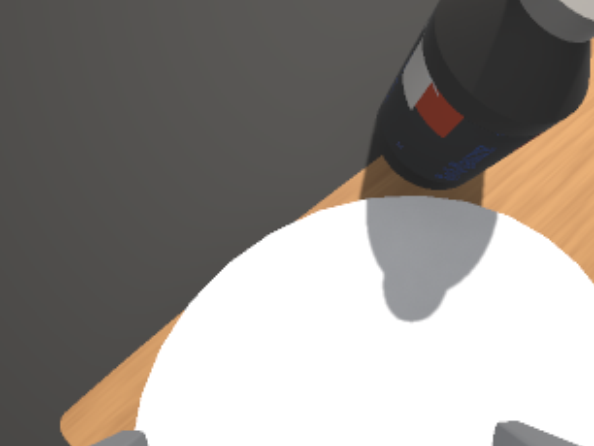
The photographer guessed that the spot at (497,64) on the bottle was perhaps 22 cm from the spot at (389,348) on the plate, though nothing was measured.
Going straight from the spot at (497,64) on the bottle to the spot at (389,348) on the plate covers 13.9 cm.
